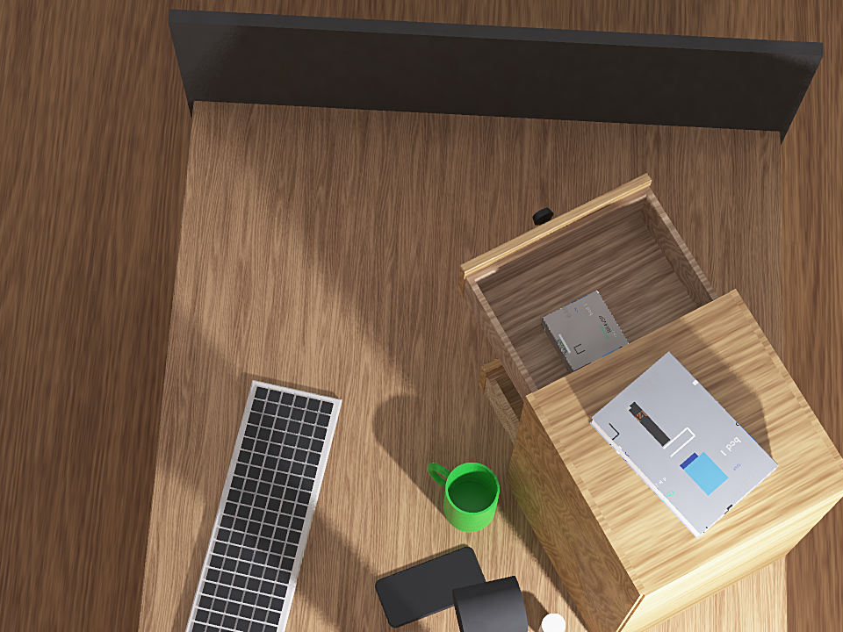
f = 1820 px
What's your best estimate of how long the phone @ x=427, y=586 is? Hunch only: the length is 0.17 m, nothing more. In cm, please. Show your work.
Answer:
Distance from the camera ≈ 247.8 cm
Edge pixels: (382, 605), (481, 568)
Apparent span = sqrt((481 - 382)^2 + (605 - 568)^2) = 106 px
Real span = distance from the camera * apparent span / focal length = 247.8 * 106 / 1820 = 14.4 cm
